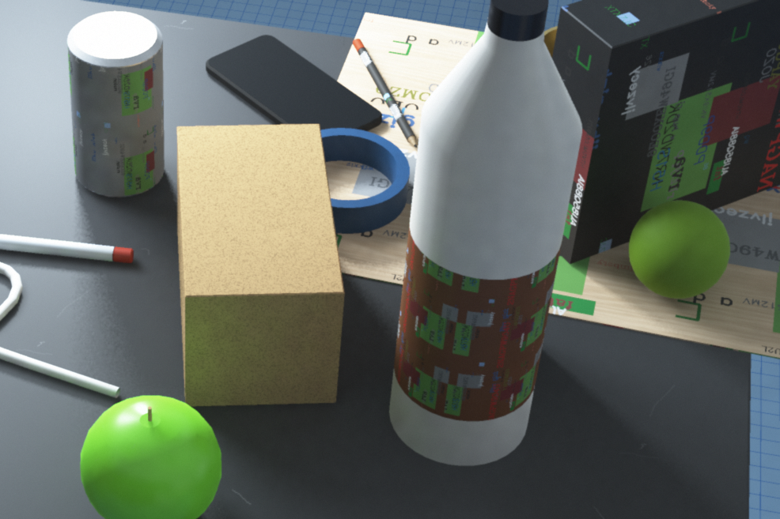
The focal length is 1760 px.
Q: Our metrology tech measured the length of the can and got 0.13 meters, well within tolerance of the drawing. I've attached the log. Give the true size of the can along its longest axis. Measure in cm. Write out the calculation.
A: Physical span ≈ 13.0 cm (given)
No estimate is needed, so the answer is 13.0 cm.
